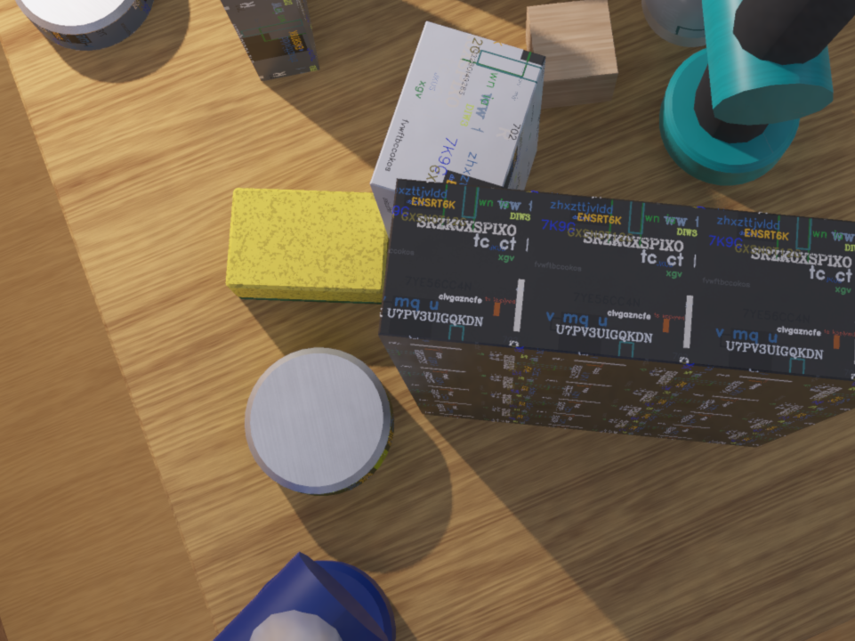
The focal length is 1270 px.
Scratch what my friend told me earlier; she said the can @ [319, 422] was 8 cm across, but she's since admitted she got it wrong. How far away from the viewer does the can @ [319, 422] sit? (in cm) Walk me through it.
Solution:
True size ≈ 8.6 cm
Edges: (245, 421), (393, 421)
Apparent size = 393 - 245 = 148 px
Distance = focal length * true size / apparent size = 1270 * 8.6 / 148 = 73.8 cm
